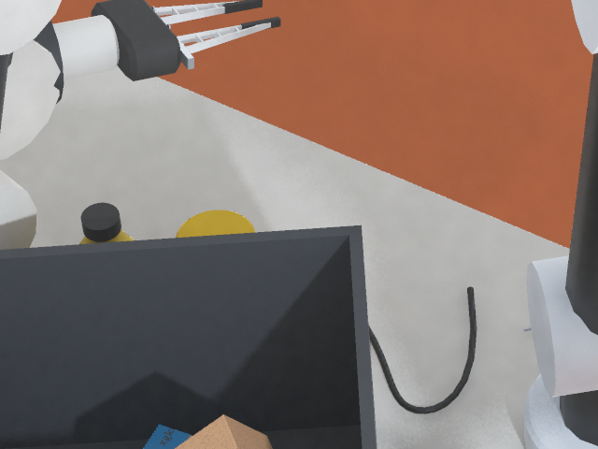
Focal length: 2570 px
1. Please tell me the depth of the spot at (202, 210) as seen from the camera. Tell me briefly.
Seen from the camera, the spot at (202, 210) lies at a depth of 225 centimeters.
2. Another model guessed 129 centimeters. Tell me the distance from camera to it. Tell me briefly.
Along the camera's viewing axis, the spot at (202, 210) is 225 centimeters out.
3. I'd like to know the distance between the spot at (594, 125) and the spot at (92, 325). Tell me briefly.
From the spot at (594, 125) to the spot at (92, 325) it is 48 centimeters.
